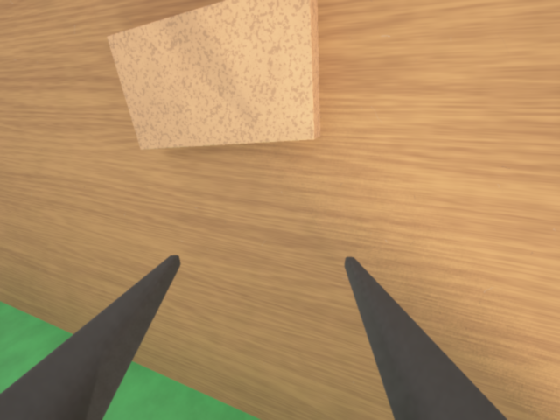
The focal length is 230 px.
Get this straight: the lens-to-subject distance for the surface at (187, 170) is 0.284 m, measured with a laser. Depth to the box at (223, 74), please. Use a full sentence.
Along the camera's viewing axis, the box at (223, 74) is 0.197 m out.

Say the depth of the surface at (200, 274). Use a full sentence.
In camera coordinates, the surface at (200, 274) has a depth of 0.349 m.

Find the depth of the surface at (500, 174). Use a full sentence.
The surface at (500, 174) is at a depth of 0.183 m.

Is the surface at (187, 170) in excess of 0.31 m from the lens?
no

